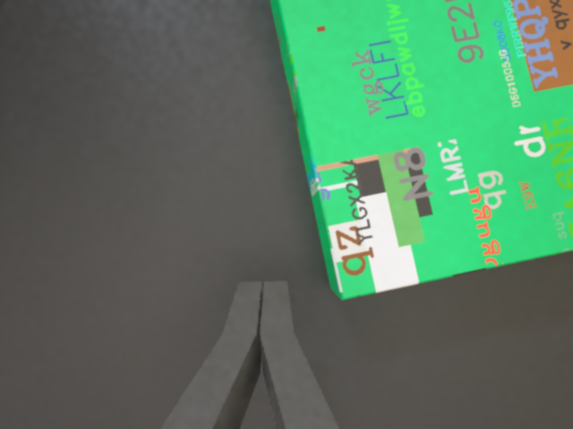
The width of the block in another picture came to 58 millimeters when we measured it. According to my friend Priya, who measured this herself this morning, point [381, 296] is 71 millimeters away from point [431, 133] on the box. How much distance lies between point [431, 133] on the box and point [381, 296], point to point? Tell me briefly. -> Using the given value, 71 millimeters.
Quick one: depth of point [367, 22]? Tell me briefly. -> That's 113 millimeters.
